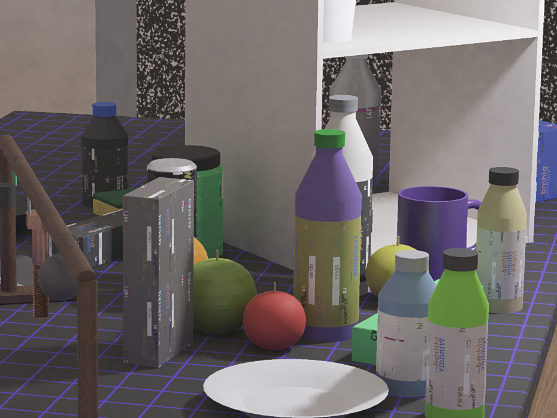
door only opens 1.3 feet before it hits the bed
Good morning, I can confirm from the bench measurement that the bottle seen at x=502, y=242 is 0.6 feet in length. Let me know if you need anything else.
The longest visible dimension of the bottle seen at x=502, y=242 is 0.6 feet.
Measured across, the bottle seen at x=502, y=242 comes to 0.2 feet.
